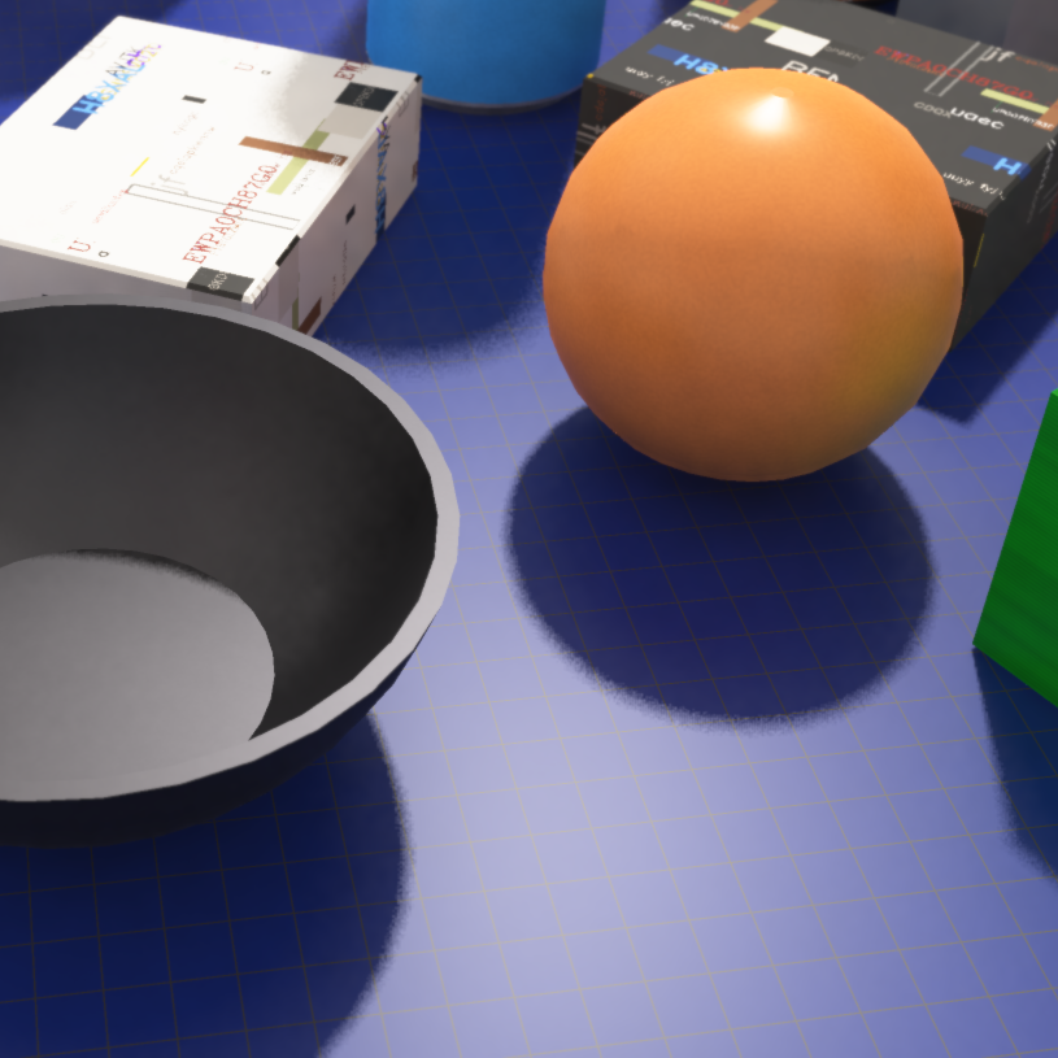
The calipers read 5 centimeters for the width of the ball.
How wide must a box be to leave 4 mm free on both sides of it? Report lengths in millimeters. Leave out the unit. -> 58
